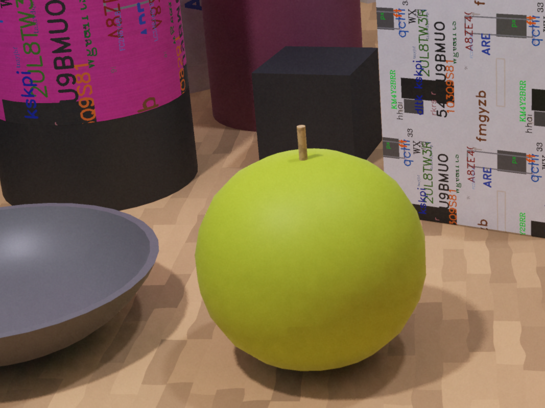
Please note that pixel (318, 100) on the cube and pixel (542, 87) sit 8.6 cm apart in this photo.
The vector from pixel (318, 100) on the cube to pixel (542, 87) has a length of 8.6 cm.
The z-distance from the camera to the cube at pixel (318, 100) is 36.3 cm.
